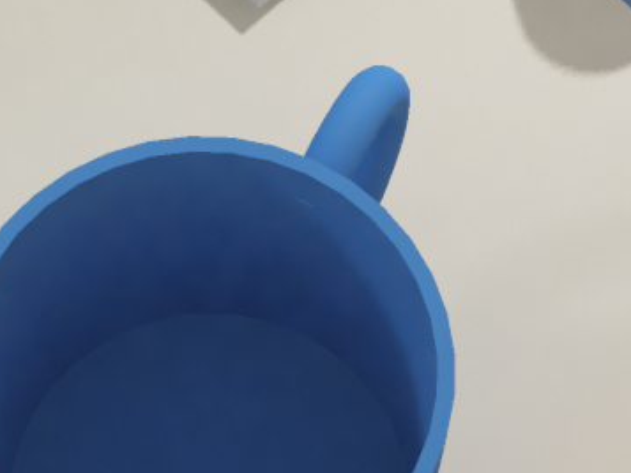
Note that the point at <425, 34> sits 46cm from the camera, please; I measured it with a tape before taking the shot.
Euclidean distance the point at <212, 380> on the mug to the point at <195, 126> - 5.2cm
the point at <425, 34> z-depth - 46cm
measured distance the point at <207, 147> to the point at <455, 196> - 8.8cm
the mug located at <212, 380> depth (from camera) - 42.8cm
